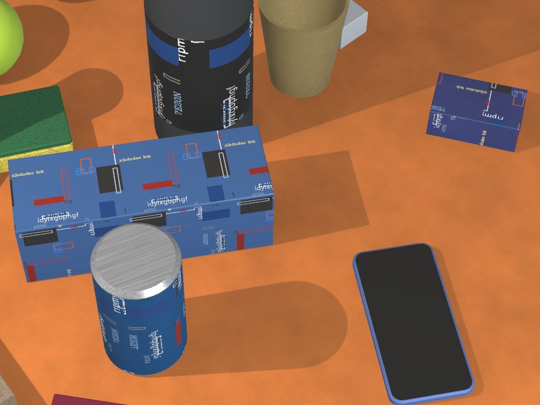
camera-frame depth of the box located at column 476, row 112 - 117 cm.
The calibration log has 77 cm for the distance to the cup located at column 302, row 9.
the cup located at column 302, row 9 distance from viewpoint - 77 cm.
